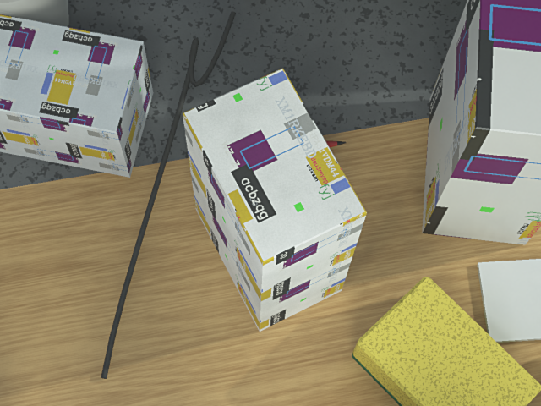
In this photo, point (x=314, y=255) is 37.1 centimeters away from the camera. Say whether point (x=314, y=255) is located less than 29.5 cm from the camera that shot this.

No

